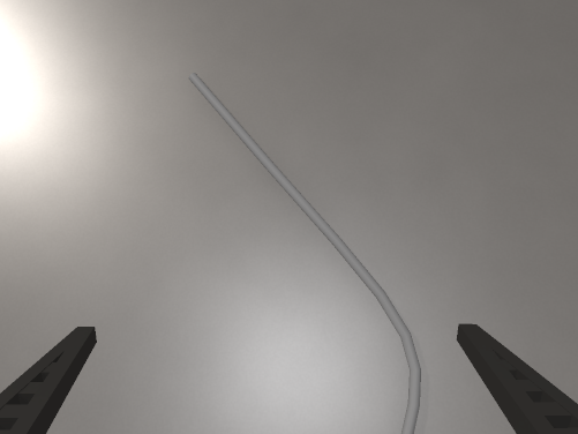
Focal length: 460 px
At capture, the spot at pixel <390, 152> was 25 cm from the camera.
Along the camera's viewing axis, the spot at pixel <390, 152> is 25 cm out.
